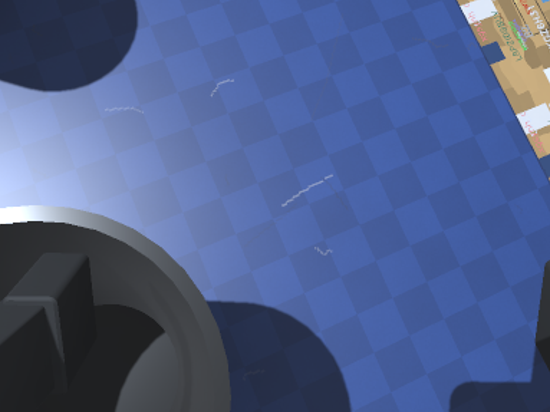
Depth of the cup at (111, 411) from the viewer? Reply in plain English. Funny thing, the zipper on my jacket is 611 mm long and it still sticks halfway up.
Estimated at 214 mm.
